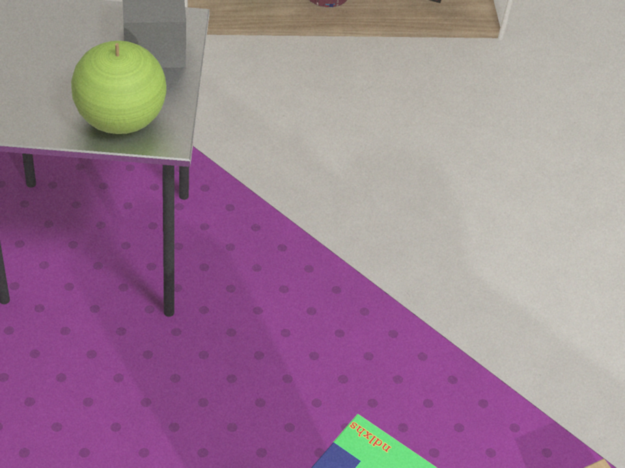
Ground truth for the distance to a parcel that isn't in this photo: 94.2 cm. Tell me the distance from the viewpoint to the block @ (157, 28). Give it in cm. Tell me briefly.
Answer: The block @ (157, 28) sits about 93.4 cm away.
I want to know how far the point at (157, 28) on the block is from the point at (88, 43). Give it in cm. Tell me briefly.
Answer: 7 cm
